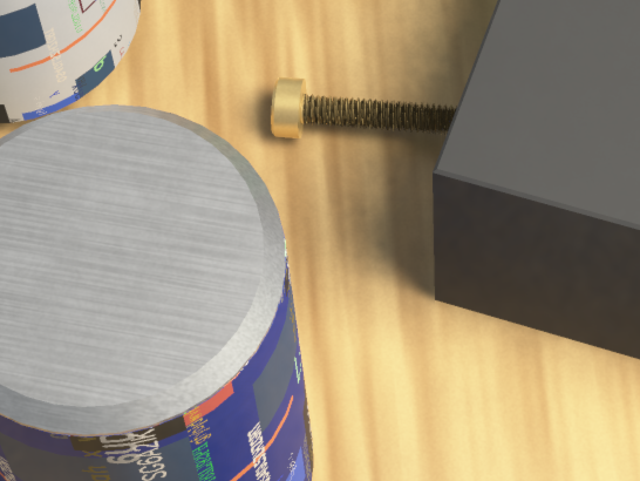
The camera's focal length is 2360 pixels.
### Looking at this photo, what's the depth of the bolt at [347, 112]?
59.3cm

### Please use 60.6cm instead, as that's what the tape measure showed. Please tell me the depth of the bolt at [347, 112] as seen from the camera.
60.6cm

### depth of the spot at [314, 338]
58.8cm

